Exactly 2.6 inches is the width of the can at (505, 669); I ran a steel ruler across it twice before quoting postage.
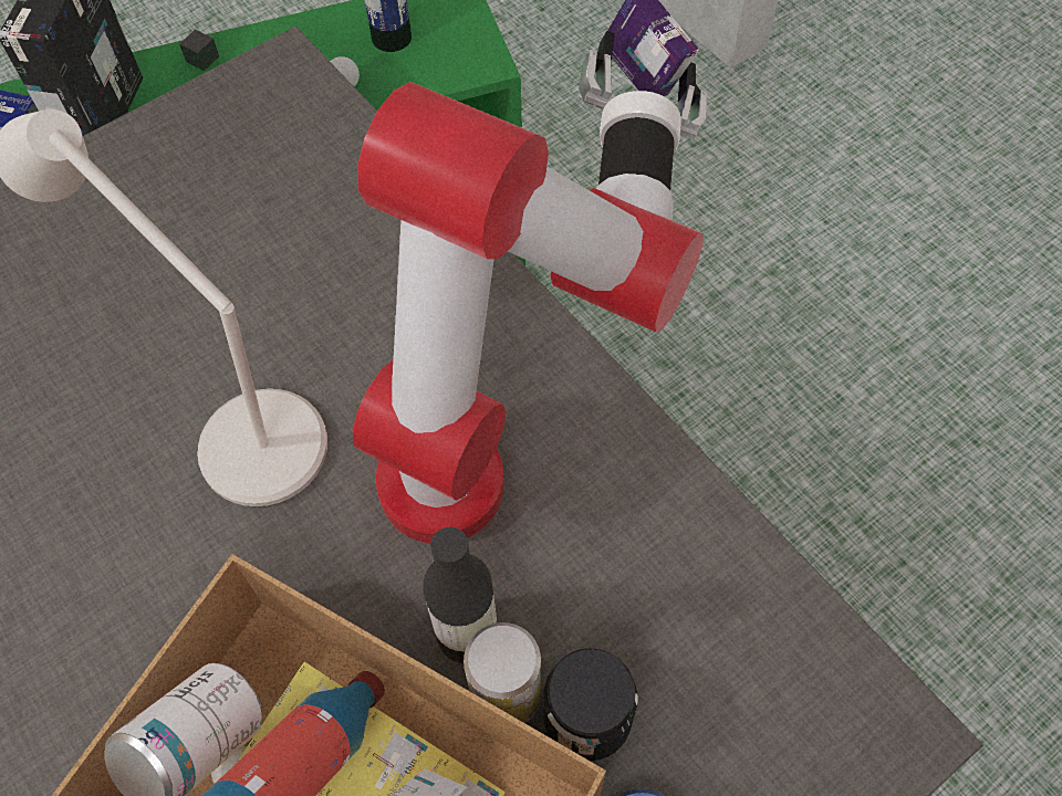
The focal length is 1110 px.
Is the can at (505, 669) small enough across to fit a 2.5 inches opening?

no

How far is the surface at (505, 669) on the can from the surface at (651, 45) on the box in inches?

26.2 inches

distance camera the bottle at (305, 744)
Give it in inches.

36.6 inches

